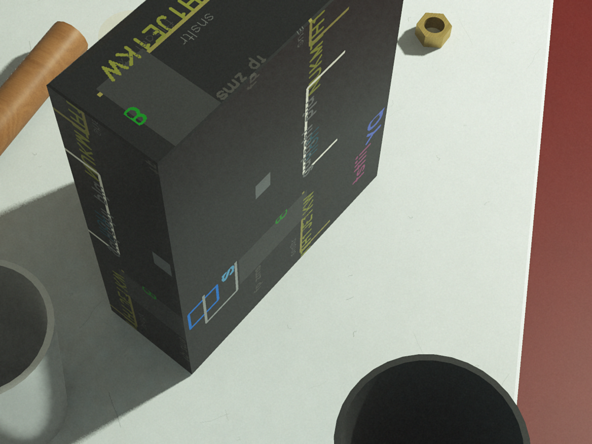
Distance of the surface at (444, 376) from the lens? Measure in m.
It's 0.507 metres away.
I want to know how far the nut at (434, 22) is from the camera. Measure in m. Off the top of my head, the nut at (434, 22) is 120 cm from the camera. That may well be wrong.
The depth is 0.699 metres.
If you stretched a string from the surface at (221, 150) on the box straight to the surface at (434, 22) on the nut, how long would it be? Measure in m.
Just about 0.294 metres.
